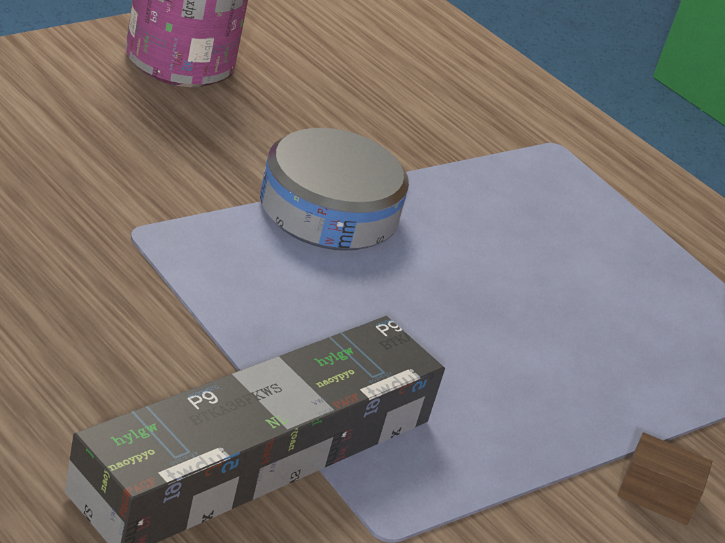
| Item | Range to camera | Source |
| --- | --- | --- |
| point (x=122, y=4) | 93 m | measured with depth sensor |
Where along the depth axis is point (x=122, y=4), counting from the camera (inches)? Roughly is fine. Roughly 93 in. The 93 m figure must have the wrong number or unit.
